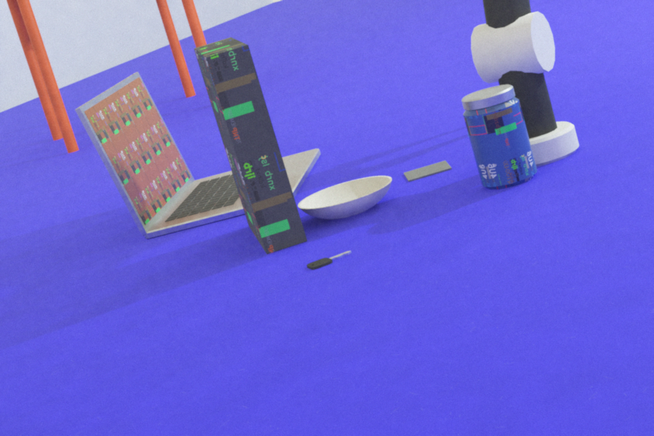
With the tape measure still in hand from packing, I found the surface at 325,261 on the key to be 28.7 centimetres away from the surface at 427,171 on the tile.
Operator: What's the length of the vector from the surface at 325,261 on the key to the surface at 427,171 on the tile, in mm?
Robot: 287 mm
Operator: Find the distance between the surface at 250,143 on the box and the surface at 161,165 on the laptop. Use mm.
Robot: roughly 422 mm
